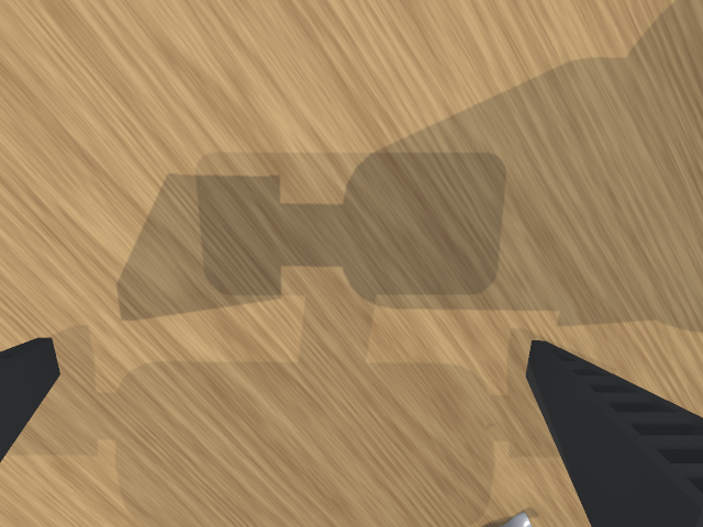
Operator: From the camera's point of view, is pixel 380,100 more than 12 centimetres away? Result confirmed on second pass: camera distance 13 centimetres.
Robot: Yes.
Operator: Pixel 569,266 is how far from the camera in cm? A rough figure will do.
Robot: The depth is 15 centimetres.
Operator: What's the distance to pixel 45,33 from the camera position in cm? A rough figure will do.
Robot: Depth: 12 centimetres.
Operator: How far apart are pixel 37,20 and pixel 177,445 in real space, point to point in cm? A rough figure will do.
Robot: It comes to 13 centimetres.
